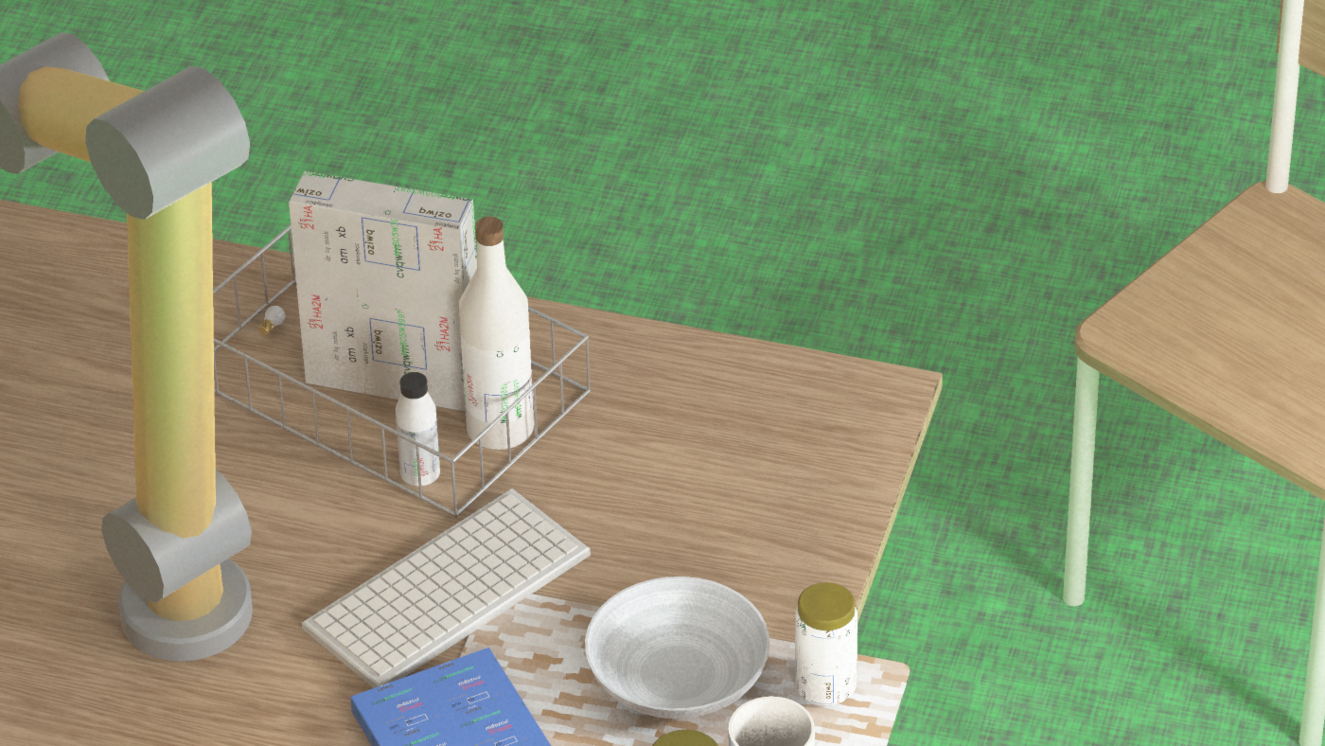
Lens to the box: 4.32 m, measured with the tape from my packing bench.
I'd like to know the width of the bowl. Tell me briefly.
Width-wise, the bowl comes in at 0.16 m.
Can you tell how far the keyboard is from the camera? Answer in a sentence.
Along the camera's viewing axis, the keyboard is 4.21 m out.
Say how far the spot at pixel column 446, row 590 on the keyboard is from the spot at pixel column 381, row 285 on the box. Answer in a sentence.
The Euclidean distance from the spot at pixel column 446, row 590 on the keyboard to the spot at pixel column 381, row 285 on the box measures 0.3 m.
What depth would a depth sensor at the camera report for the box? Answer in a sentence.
In camera coordinates, the box has a depth of 4.32 m.
